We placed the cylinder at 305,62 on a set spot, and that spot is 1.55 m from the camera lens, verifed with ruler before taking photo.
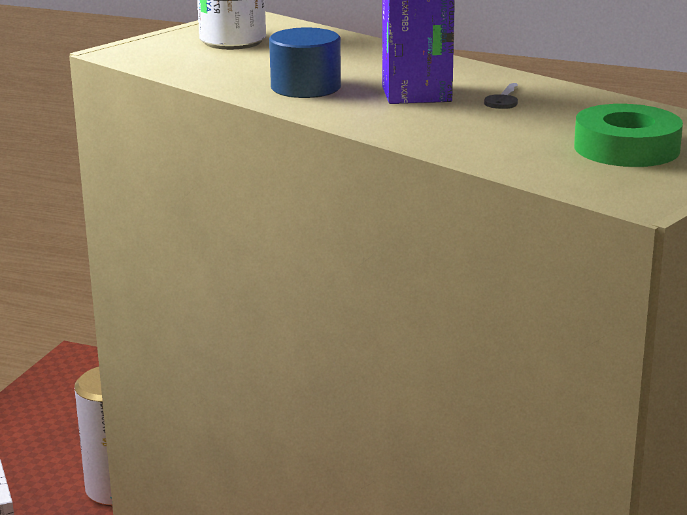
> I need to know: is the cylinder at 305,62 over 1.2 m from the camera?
Yep.
